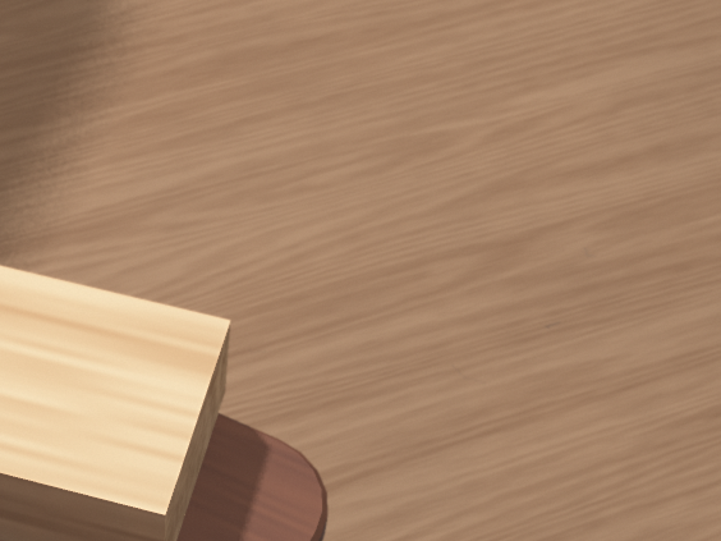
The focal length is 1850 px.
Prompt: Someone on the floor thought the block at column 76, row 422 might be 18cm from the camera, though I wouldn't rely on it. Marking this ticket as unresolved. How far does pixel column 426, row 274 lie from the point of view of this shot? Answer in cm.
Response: 52.2

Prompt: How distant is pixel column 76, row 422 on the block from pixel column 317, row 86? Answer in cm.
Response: 29.4

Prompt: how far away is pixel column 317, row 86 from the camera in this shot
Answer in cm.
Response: 56.6

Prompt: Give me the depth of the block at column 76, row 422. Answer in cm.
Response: 28.4

